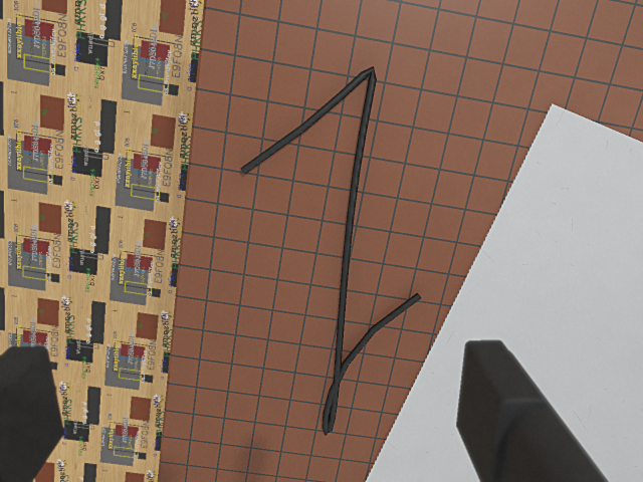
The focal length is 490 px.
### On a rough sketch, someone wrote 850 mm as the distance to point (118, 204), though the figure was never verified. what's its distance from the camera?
1027 mm

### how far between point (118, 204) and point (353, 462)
828 mm

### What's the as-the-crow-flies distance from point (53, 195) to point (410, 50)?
945 mm

